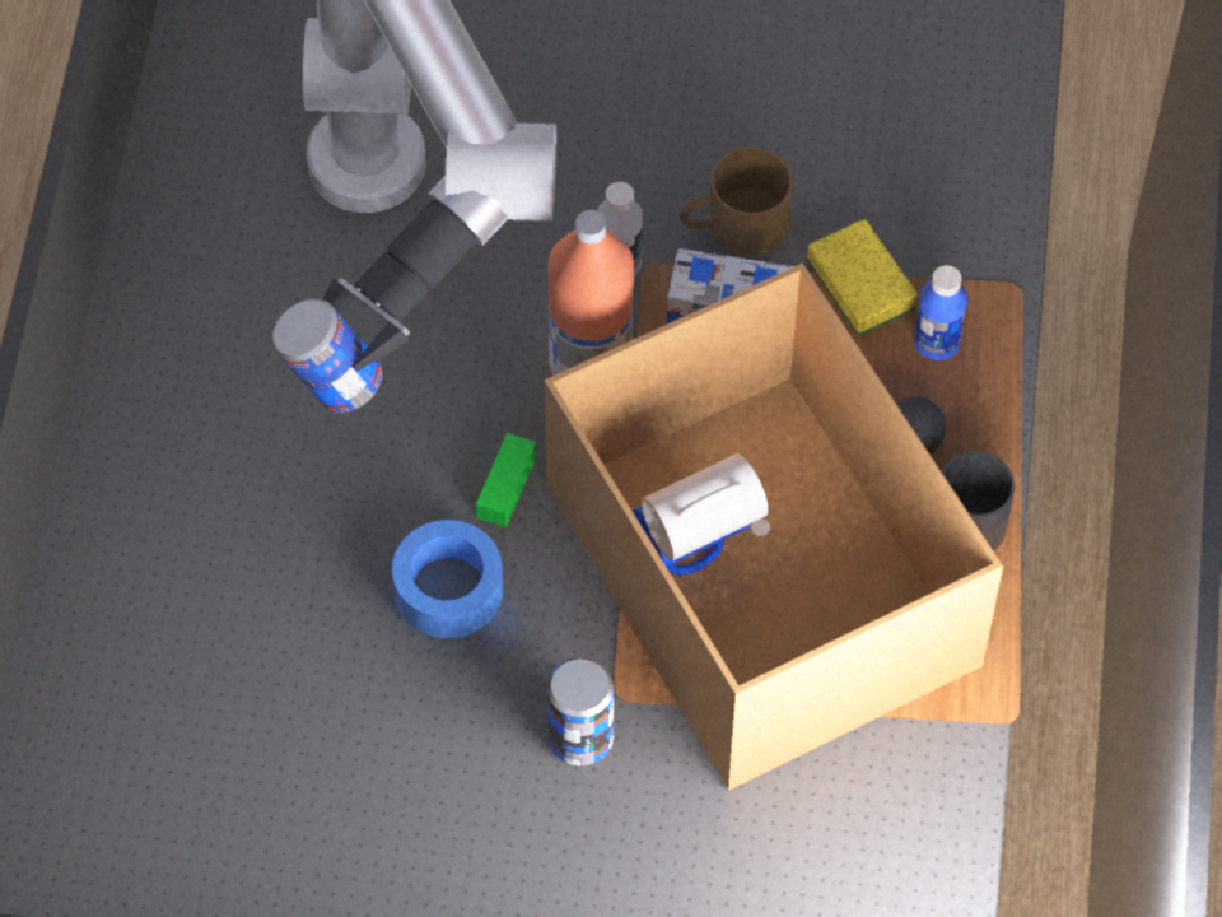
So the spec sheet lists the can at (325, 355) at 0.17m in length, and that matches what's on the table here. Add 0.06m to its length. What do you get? 0.23m.
